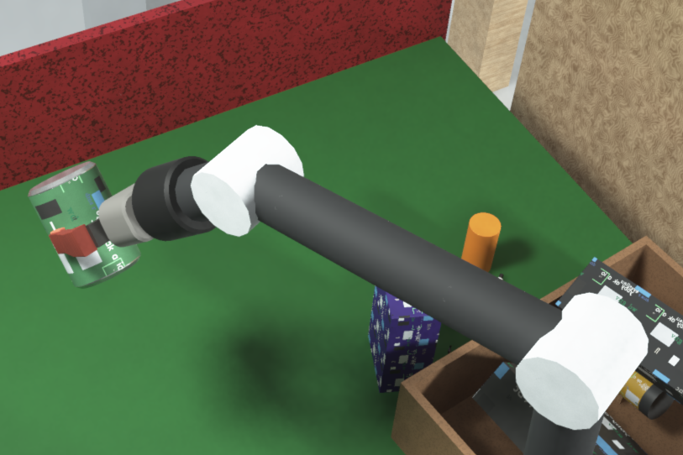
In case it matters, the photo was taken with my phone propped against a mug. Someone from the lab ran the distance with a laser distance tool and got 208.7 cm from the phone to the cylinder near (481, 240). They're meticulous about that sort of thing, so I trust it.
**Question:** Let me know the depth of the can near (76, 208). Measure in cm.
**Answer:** It's 154.1 centimetres away.

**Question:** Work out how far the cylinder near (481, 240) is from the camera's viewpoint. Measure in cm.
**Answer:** 208.7 centimetres, as you mentioned.

